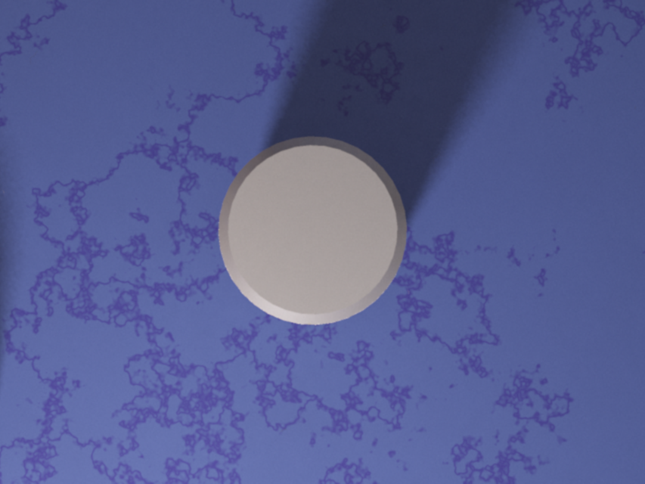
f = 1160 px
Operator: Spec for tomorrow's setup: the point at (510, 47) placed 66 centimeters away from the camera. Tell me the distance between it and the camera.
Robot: ~56.7 centimeters
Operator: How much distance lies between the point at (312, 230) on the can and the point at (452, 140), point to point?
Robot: ~13.9 centimeters
